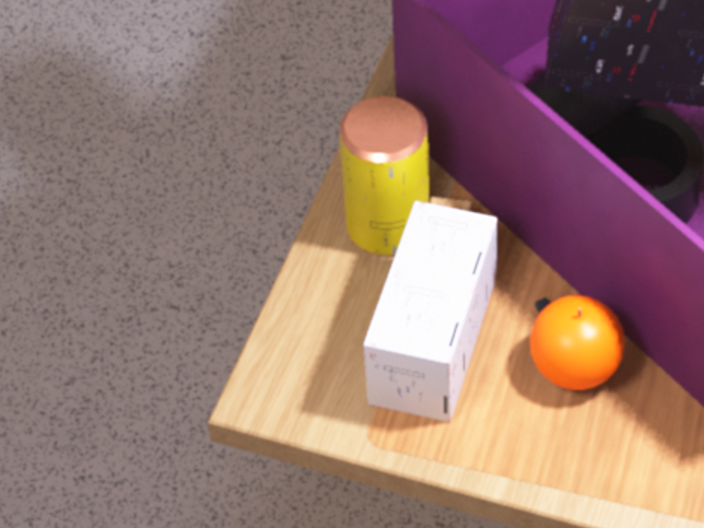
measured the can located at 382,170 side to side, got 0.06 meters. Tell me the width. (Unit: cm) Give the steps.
Actual span = 6.0 cm (your figure)
No estimate is needed, so the answer is 6.0 cm.
